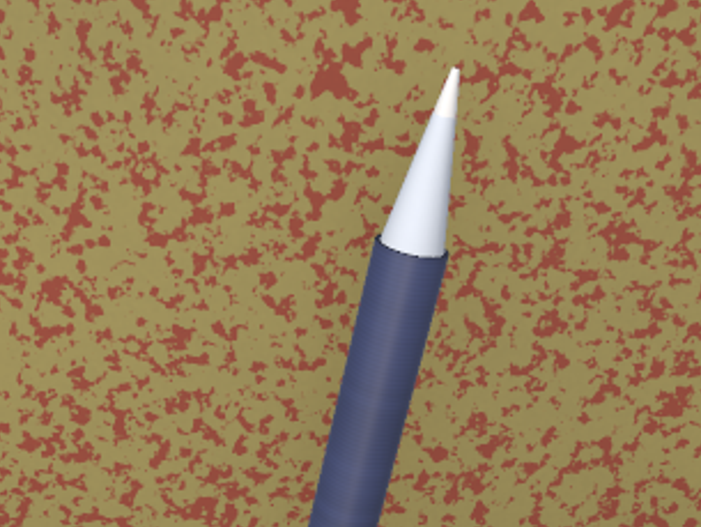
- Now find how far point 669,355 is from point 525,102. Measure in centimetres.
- 3.5 centimetres
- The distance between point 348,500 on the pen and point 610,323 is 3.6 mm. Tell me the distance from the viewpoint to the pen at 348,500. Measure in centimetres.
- 11.2 centimetres
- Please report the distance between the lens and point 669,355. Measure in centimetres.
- 11.9 centimetres
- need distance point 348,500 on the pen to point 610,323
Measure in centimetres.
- Roughly 3.6 centimetres. The 3.6 mm figure must have the wrong number or unit.
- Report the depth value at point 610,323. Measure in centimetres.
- 11.6 centimetres
